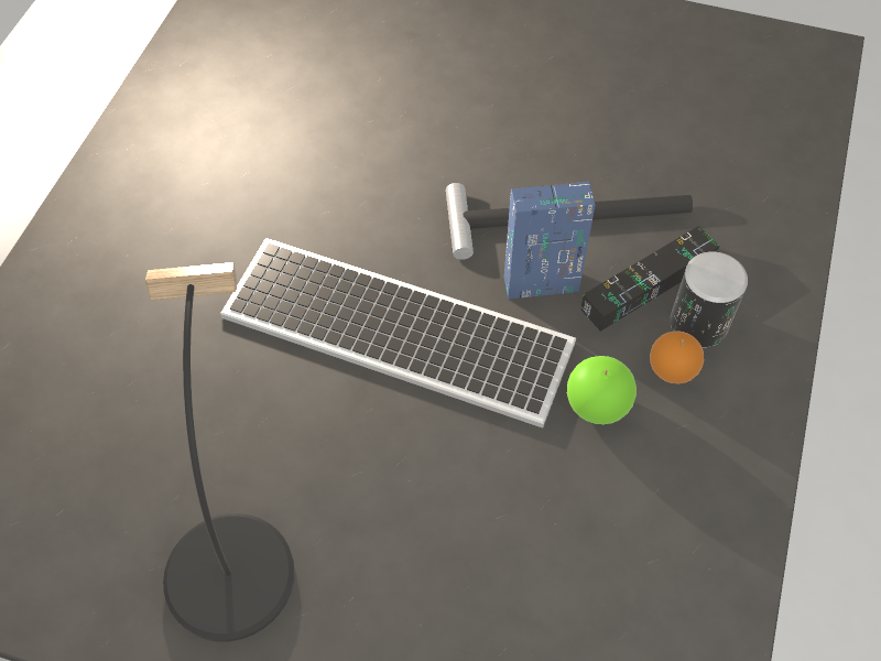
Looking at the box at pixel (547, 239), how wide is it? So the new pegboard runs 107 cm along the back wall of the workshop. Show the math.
Distance: about 126.9 cm
Opposite edges: (507, 237), (587, 243)
Apparent size = sqrt((587 - 507)^2 + (243 - 237)^2) = 80 px
Focal length: about 1050 px
Actual size = distance * apparent size / focal length = 126.9 * 80 / 1050 = 9.7 cm
